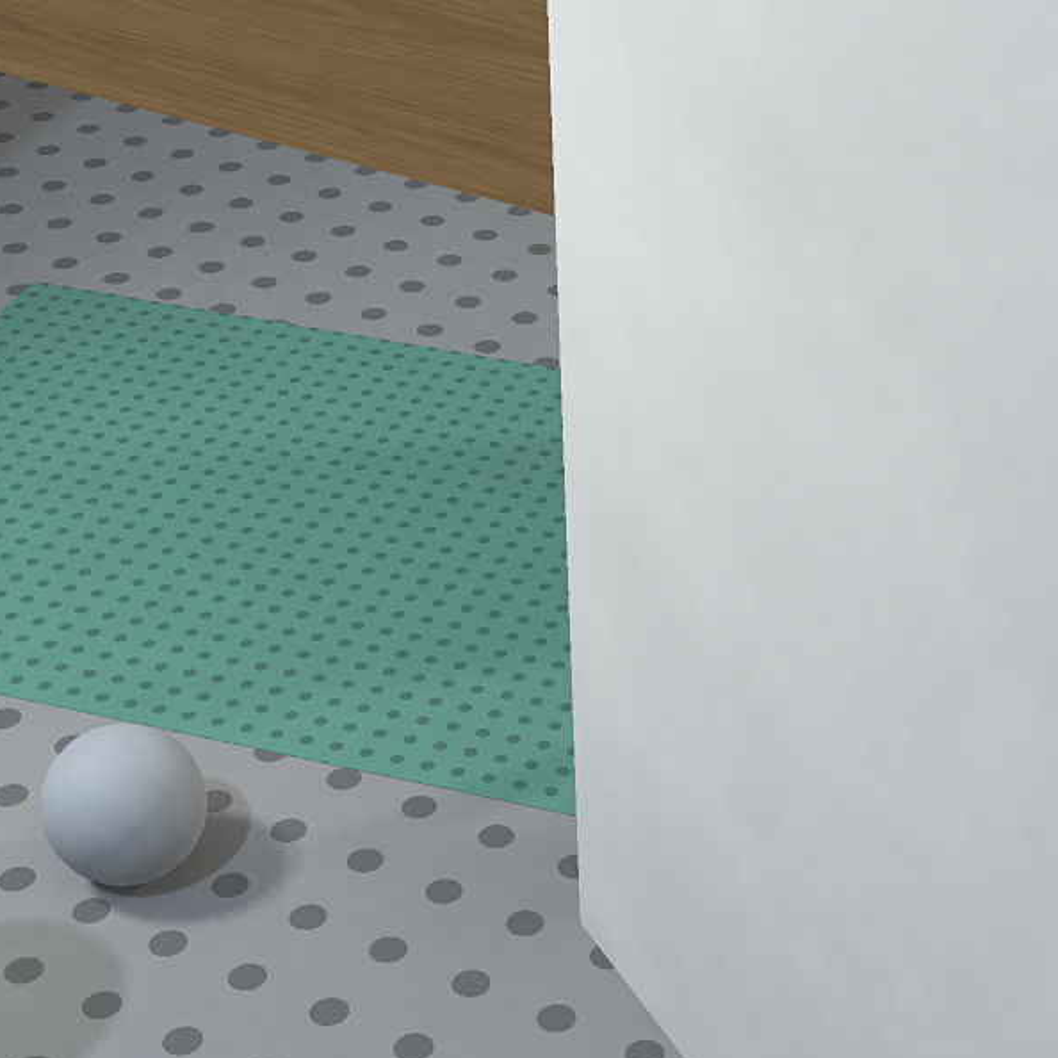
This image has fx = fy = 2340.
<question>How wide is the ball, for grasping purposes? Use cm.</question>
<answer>4.2 cm</answer>
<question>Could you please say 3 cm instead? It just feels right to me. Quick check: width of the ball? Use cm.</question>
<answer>4.2 cm</answer>
